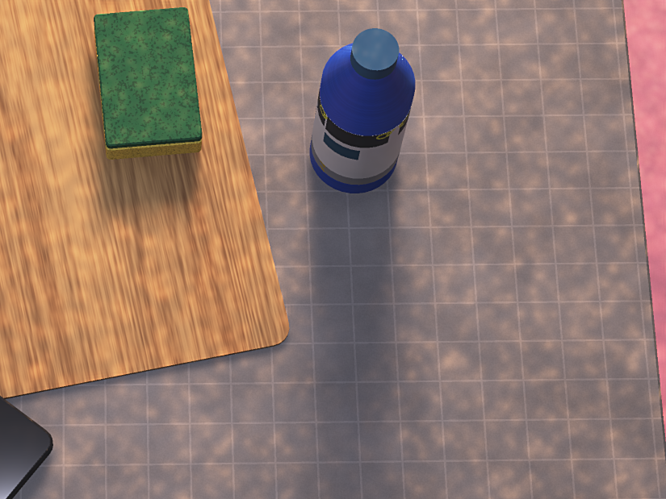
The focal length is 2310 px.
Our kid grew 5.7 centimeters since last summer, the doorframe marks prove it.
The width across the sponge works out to 7 centimeters.
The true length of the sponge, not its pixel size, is 11 centimeters.
